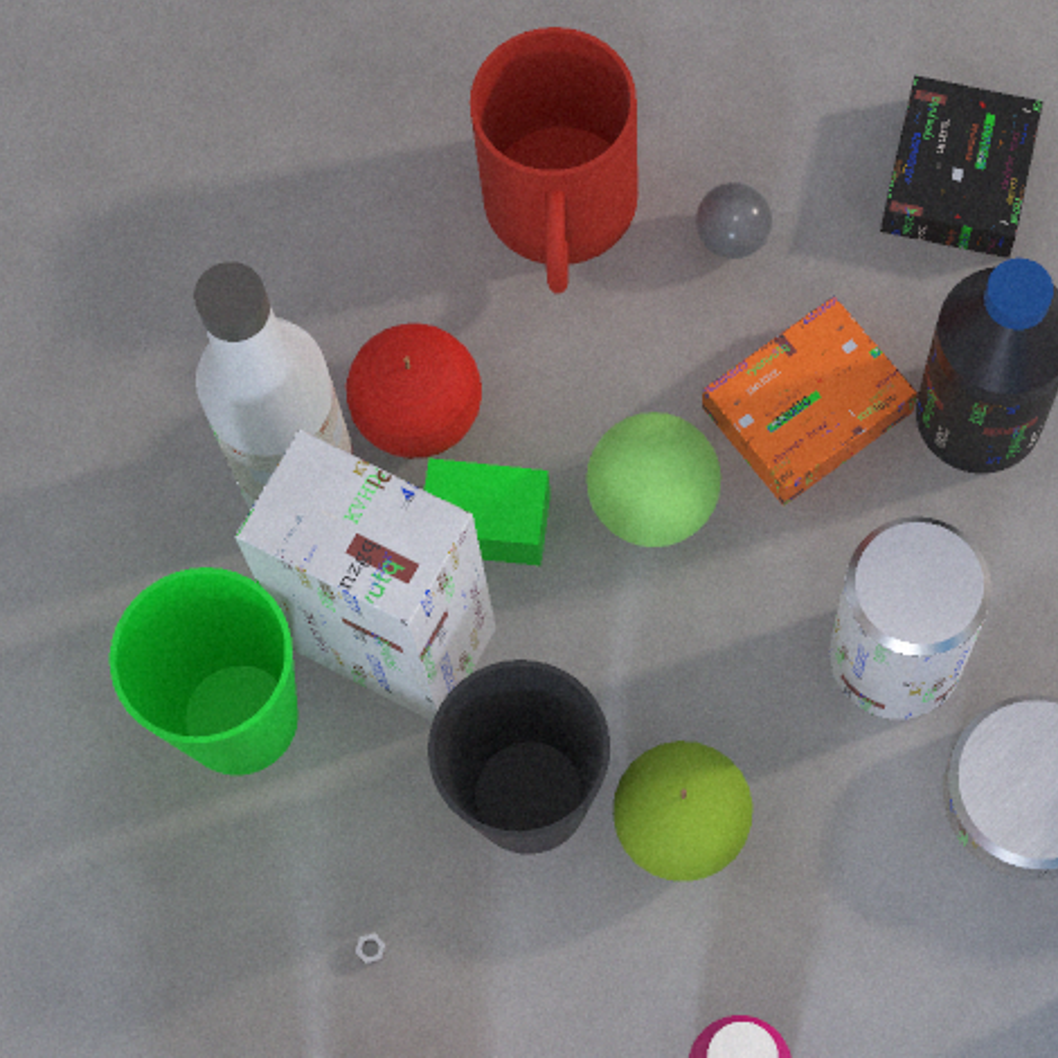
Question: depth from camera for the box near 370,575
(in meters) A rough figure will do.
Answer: 1.1

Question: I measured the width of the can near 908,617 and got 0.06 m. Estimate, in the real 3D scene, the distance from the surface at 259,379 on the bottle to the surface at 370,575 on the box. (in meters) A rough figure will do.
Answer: 0.1

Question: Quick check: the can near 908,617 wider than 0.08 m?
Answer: no

